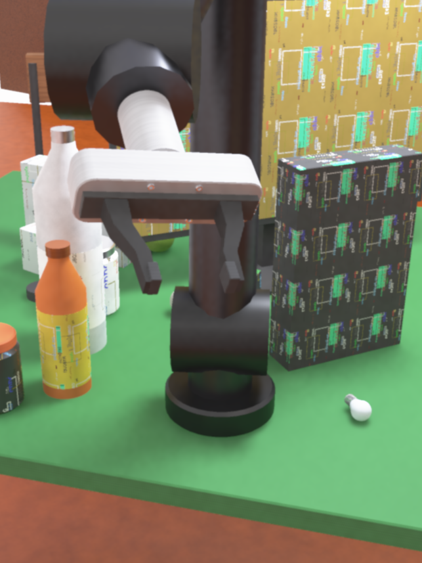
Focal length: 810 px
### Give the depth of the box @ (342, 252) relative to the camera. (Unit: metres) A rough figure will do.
1.06 m

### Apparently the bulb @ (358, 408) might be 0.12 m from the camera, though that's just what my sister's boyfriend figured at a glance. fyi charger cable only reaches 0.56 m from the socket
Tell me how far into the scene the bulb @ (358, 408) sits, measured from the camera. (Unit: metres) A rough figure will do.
0.98 m

